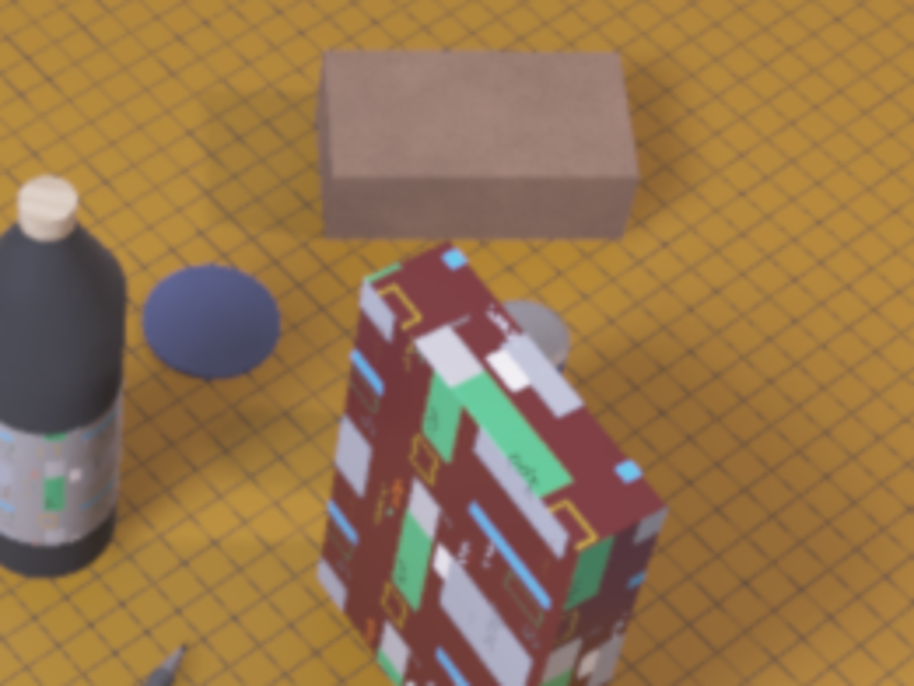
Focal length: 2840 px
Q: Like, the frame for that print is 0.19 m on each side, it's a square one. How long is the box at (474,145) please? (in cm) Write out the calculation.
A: Depth ≈ 182.4 cm
Edges: (320, 147), (632, 147)
Size in the image = 632 − 320 = 312 px
Physical size = depth × size in the image ÷ focal length = 182.4 × 312 ÷ 2840 = 20.0 cm
